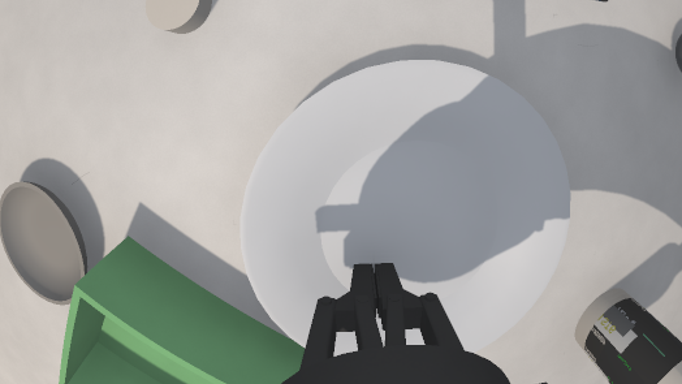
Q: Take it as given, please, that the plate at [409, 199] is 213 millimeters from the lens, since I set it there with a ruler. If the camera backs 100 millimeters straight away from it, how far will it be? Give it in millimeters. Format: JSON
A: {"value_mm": 313}
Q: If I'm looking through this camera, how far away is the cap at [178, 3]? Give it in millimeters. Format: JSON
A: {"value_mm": 159}
